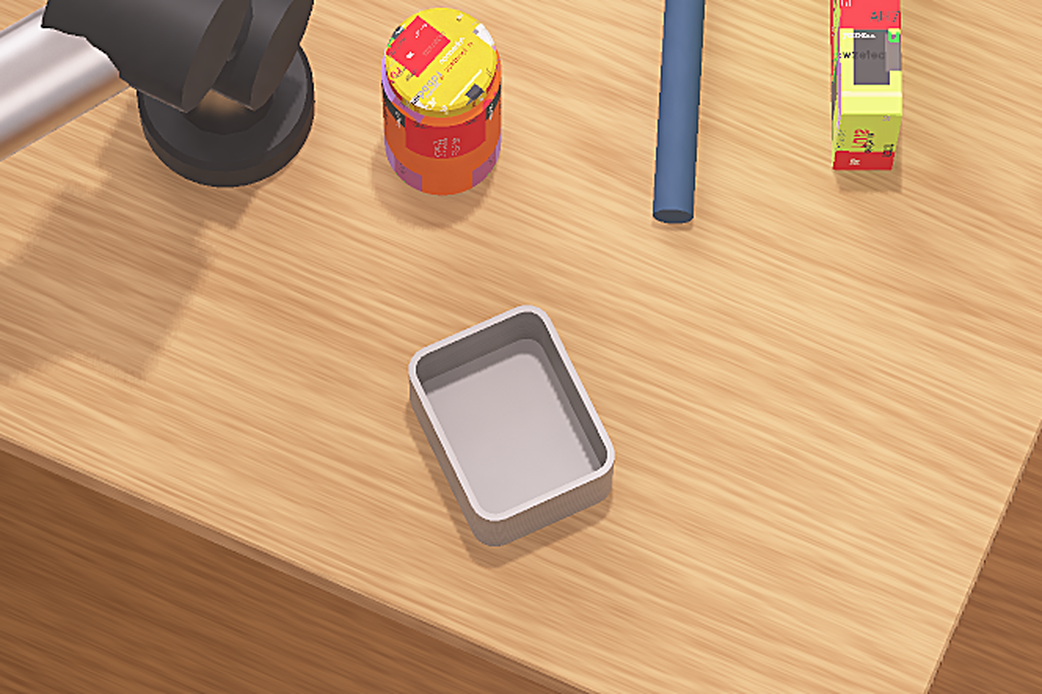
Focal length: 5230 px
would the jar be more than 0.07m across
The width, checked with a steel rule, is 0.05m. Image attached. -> no
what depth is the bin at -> approx. 2.26m
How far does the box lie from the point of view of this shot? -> approx. 2.27m
